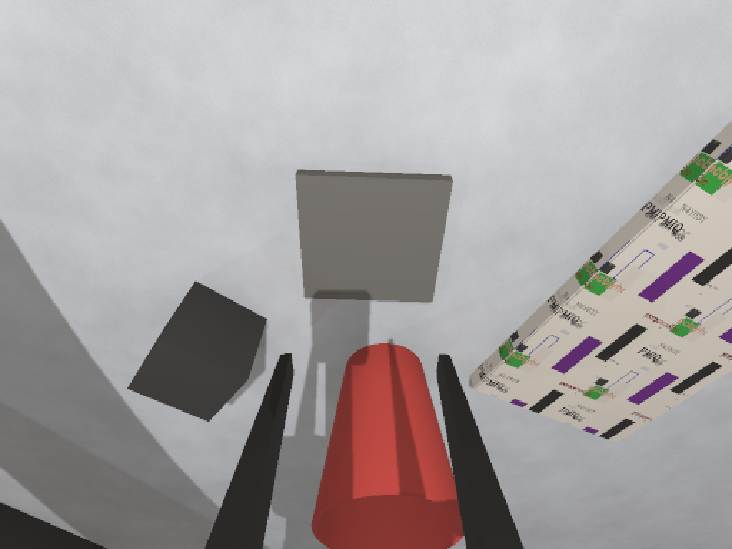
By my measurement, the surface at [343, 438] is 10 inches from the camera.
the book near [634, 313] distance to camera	11 inches.
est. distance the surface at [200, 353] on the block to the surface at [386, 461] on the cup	5 inches.
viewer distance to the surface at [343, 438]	10 inches.
